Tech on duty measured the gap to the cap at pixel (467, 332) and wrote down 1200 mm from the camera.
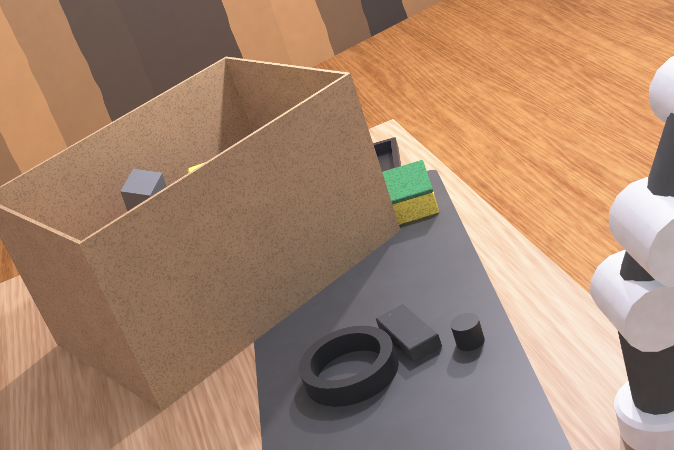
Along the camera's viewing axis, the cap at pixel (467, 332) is 1200 mm out.
